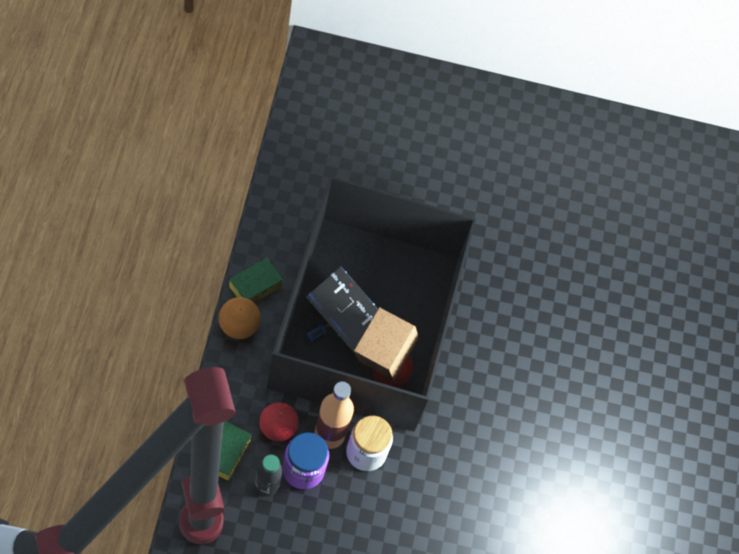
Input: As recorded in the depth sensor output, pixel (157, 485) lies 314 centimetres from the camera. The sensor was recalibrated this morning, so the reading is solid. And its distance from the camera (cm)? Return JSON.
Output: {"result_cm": 314}
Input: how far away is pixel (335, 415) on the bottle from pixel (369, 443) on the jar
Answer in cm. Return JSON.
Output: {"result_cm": 8}
